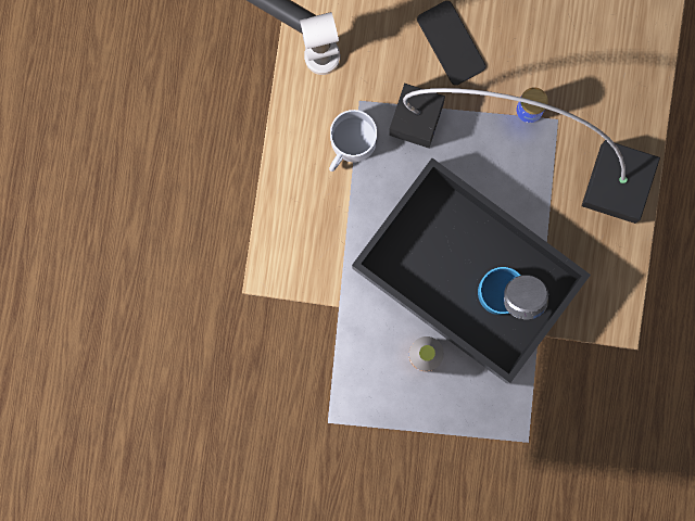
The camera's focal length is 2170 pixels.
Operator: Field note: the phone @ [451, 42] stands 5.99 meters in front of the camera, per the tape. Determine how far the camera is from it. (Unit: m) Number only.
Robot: 5.99
